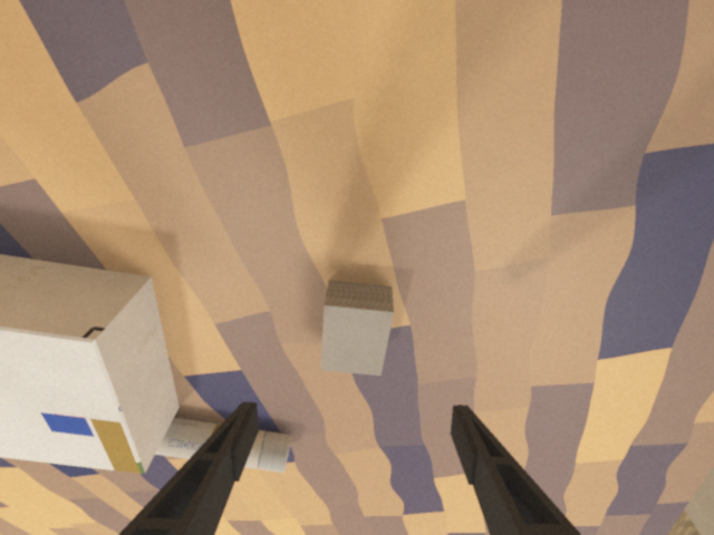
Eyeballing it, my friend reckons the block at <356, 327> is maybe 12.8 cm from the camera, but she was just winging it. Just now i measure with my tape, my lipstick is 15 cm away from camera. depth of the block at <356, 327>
approx. 13 cm
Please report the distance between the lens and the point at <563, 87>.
approx. 9.7 cm
